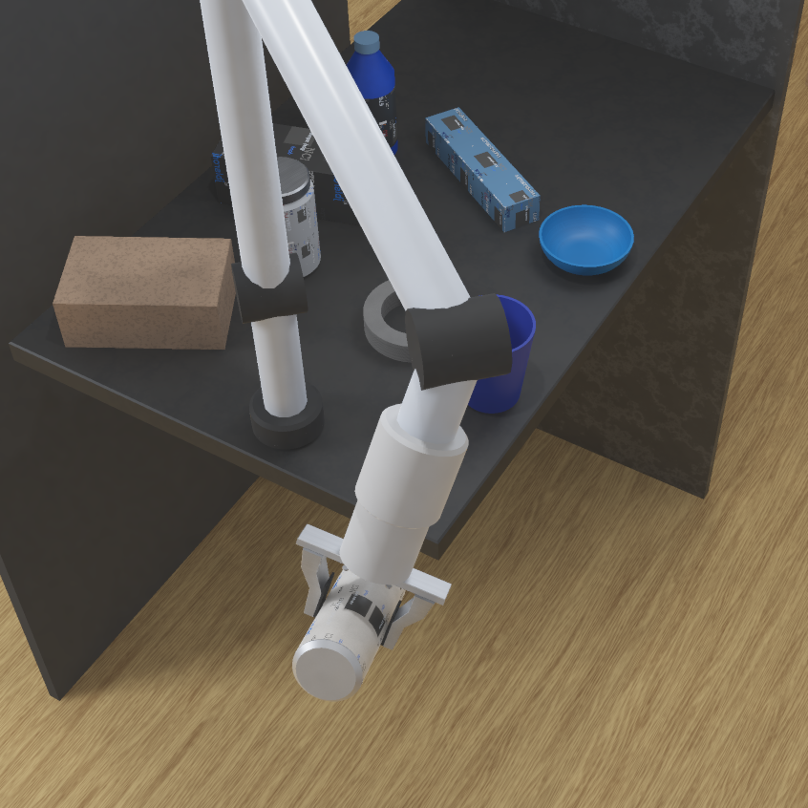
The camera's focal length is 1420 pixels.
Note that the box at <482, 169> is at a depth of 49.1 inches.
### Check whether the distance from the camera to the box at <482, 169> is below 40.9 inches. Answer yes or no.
No

